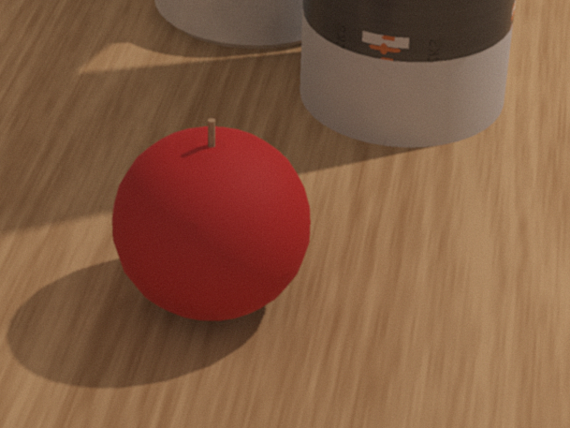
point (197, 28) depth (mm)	781
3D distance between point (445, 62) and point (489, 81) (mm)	29
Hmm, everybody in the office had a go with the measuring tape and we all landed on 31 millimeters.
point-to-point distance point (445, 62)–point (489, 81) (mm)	31
